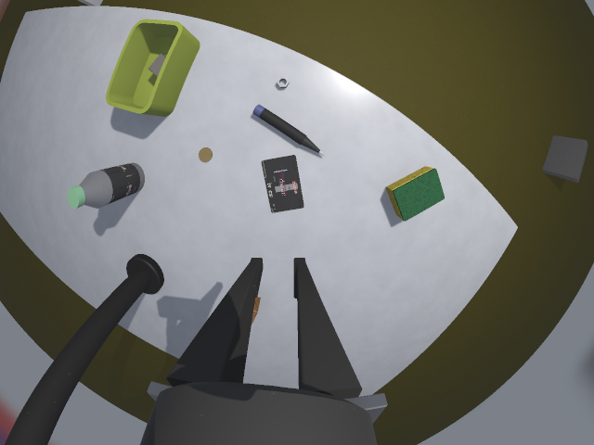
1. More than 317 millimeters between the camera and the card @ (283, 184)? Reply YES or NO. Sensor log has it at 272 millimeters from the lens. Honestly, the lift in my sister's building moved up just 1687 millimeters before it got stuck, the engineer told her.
NO
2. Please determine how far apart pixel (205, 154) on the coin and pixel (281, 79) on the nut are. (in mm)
Straight line: 125 millimeters.
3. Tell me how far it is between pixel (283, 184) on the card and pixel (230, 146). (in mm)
It comes to 78 millimeters.
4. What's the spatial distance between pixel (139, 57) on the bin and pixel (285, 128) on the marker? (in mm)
I get 218 millimeters.
